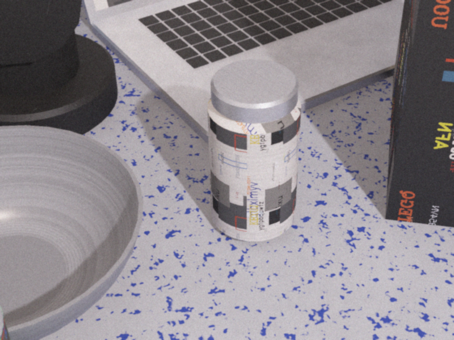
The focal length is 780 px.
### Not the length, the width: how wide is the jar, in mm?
60 mm

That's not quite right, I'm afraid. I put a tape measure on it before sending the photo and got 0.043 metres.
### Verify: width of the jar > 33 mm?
yes

